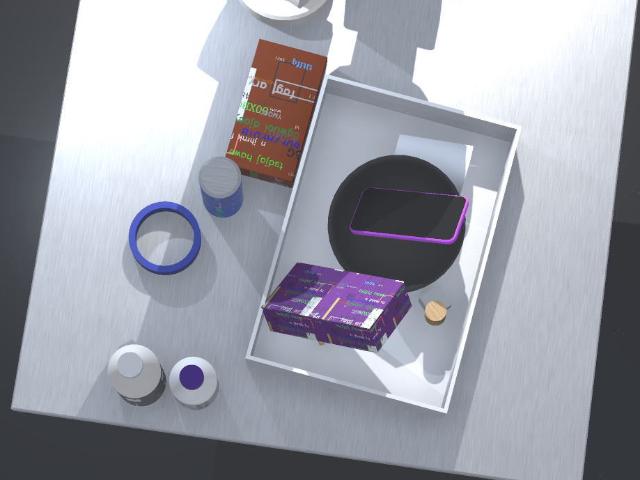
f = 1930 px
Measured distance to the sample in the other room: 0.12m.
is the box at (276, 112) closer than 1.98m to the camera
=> nope
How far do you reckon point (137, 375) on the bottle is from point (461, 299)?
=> approx. 0.46m
